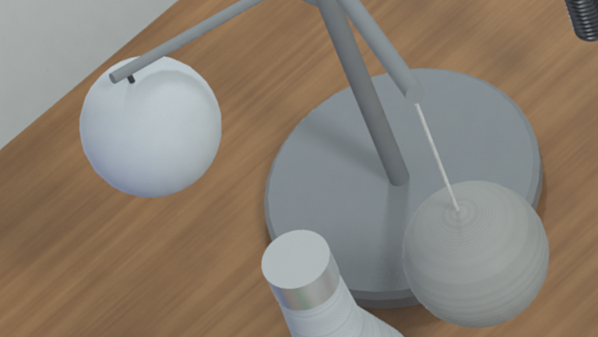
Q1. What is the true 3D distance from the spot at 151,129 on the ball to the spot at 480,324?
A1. about 0.6 ft

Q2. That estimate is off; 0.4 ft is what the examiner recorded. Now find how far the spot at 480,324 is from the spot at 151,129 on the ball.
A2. 0.4 ft

